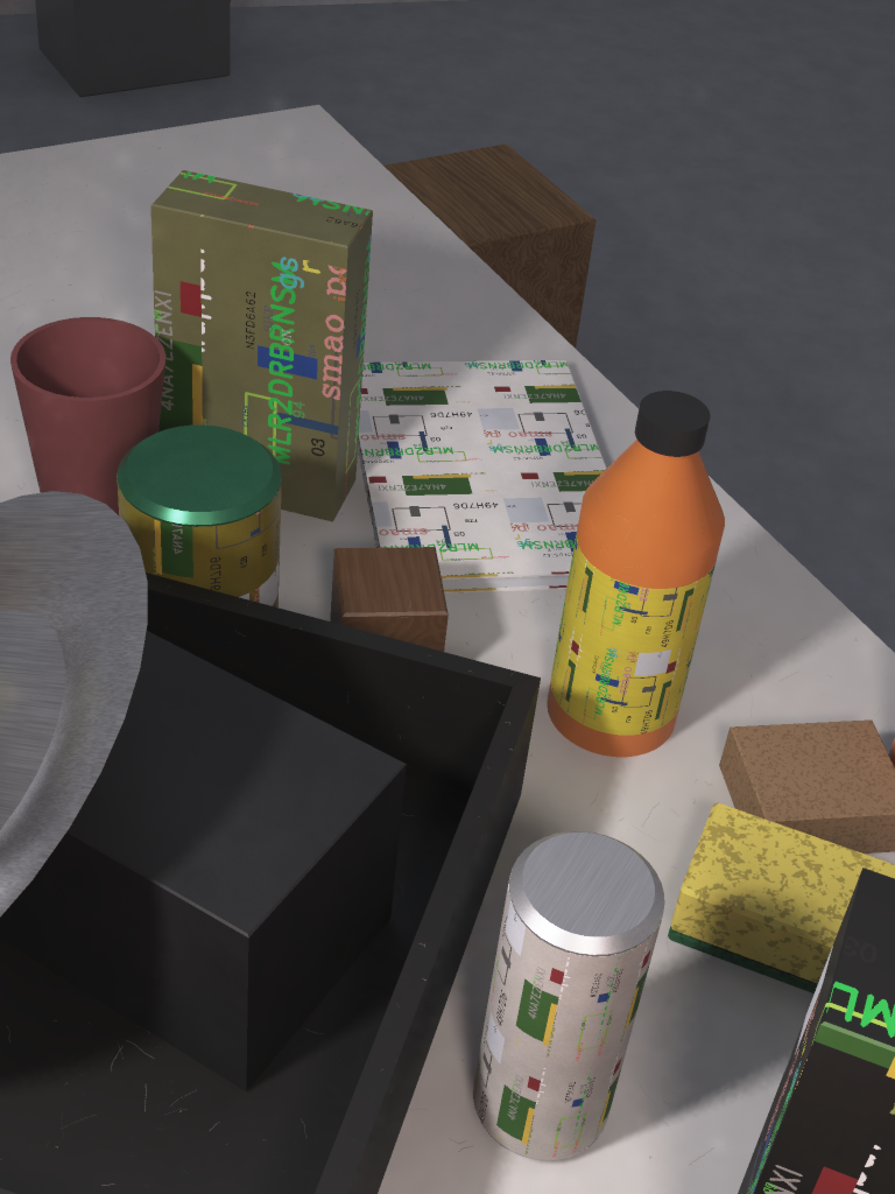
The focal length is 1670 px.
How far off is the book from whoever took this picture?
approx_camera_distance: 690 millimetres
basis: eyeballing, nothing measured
The camera is 944 millimetres from the book.
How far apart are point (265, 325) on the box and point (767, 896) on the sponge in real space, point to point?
375 millimetres or so.
